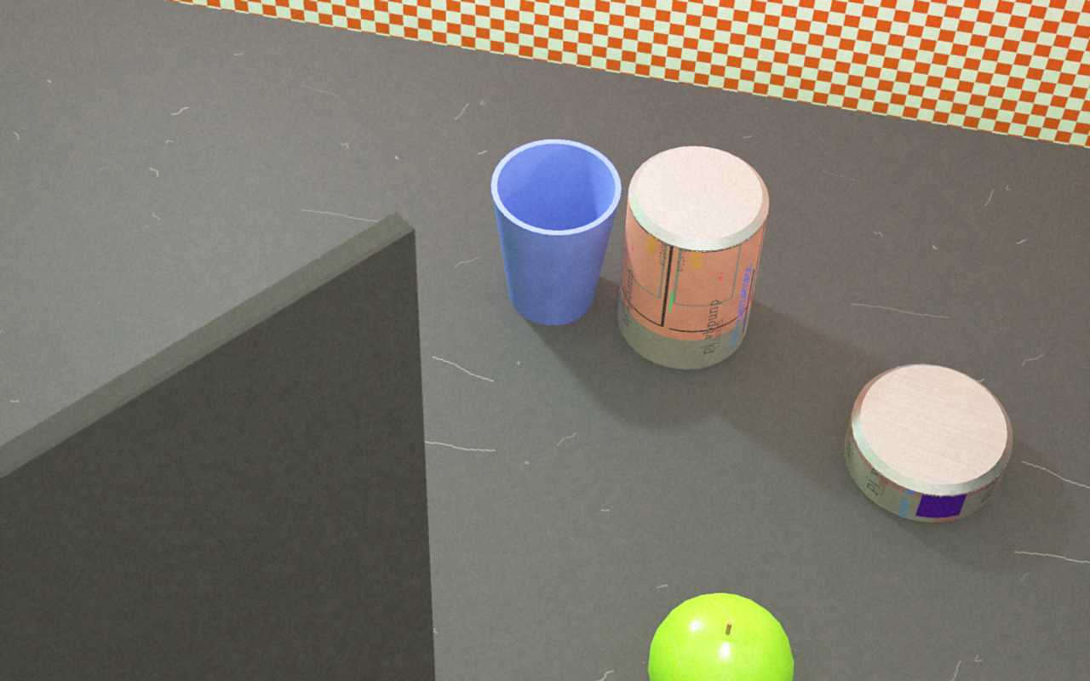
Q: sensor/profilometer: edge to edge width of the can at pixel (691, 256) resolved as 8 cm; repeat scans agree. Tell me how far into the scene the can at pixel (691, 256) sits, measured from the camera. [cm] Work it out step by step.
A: Physical size: about 8.0 cm (from the question)
Opposite edges: (623, 252), (757, 264)
Apparent size = sqrt((757 - 623)^2 + (264 - 252)^2) = 135 px
Focal length: about 1840 px
Distance = focal length * physical size / apparent size = 1840 * 8.0 / 135 = 109.0 cm
